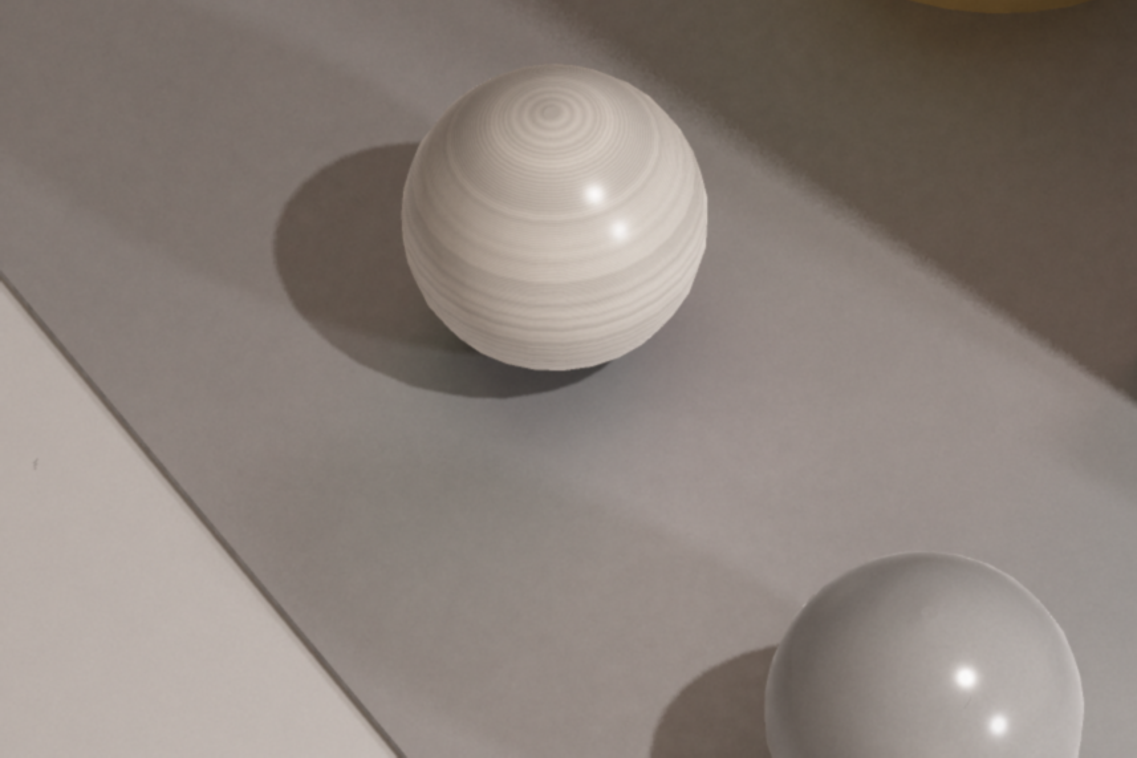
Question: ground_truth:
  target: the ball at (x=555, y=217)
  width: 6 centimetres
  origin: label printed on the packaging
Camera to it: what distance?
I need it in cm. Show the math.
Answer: Actual span ≈ 6.0 cm (as stated)
Edge pixels: (402, 217), (706, 217)
Span in the image = 706 - 402 = 304 px
Focal length ≈ 5220 px
Distance = focal length · actual span / span in the image = 5220 · 6.0 / 304 = 103.0 cm
